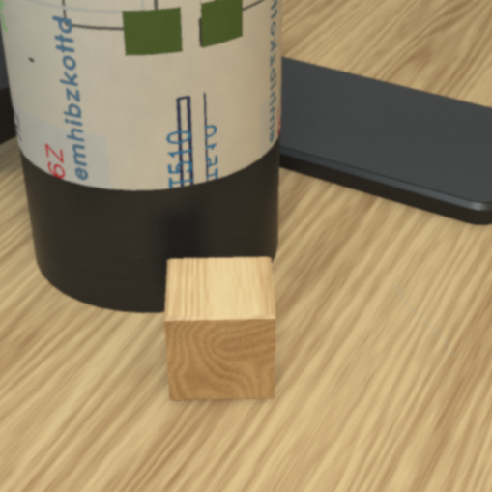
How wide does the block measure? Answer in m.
0.027 m
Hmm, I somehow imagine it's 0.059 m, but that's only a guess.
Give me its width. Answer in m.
0.027 m
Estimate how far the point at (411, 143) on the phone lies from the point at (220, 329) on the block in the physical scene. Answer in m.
0.143 m
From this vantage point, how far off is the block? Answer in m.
0.269 m
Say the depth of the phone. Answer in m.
0.376 m
